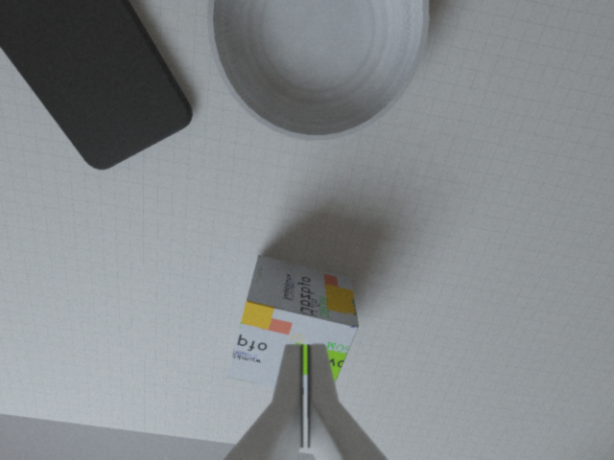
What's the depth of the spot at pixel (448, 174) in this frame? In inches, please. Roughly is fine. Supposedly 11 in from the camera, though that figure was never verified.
10

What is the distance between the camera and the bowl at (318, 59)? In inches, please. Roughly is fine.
9

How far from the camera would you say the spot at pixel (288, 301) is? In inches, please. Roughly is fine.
9

